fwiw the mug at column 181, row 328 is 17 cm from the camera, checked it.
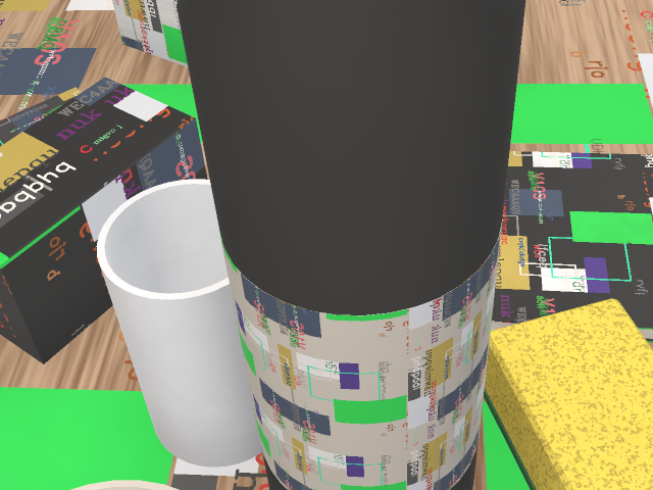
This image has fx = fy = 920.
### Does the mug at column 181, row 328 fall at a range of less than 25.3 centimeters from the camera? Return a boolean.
True

